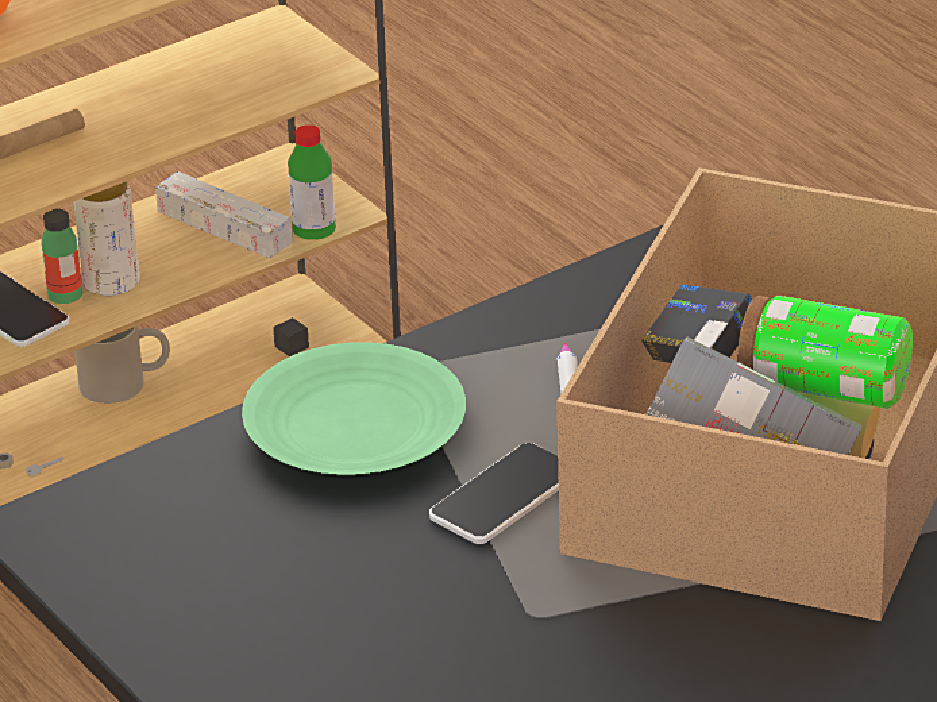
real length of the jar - 0.5 ft
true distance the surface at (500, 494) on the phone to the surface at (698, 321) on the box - 0.8 ft
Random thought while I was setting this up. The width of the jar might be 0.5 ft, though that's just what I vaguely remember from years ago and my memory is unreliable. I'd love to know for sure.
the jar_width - 0.3 ft
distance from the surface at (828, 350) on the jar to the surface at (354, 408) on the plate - 1.6 ft
